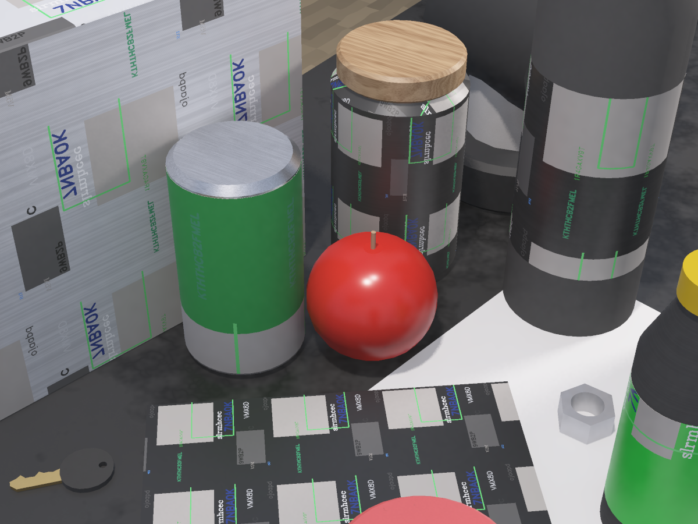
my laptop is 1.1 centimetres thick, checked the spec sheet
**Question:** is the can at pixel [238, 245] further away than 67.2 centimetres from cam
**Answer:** no

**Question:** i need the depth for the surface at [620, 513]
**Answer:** Depth: 49 centimetres.

